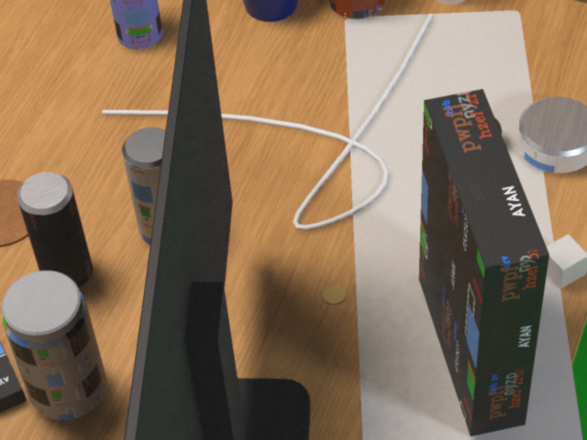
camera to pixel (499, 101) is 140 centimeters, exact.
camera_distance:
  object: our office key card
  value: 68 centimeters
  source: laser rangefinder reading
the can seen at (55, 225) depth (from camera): 121 centimeters
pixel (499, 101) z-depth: 140 centimeters
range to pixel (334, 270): 129 centimeters
